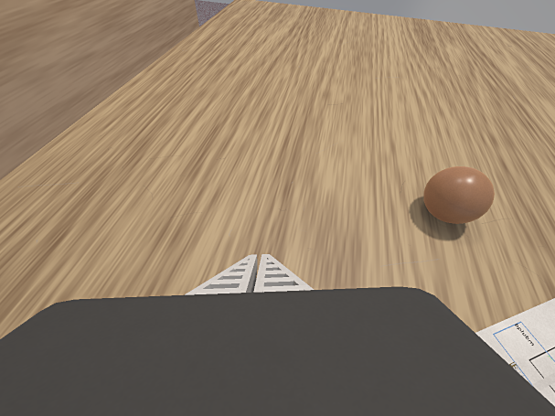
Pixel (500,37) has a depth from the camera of 46.4 cm.
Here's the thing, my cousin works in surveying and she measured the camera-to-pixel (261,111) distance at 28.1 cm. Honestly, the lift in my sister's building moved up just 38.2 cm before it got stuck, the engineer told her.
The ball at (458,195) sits 16.3 cm from the camera.
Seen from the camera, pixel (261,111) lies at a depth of 28.1 cm.
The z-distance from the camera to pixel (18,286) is 15.2 cm.
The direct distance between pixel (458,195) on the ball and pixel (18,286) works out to 28.9 cm.
